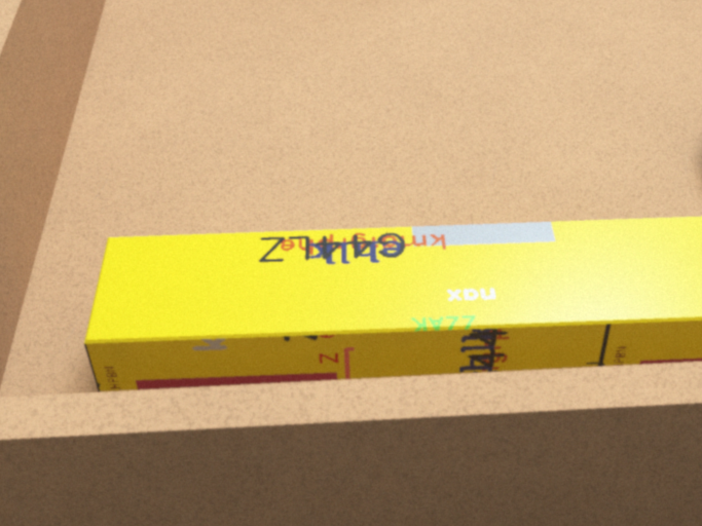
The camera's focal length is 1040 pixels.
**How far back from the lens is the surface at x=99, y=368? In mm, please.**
312 millimetres

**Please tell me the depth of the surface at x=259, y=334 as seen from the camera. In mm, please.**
304 millimetres

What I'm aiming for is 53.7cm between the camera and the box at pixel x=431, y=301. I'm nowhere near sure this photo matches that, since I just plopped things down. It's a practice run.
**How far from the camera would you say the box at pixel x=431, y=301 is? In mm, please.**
311 millimetres

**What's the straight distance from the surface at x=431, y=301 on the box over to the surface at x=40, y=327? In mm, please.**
139 millimetres

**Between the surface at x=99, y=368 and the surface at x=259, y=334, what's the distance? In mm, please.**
50 millimetres

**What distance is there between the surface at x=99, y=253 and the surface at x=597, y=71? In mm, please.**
234 millimetres

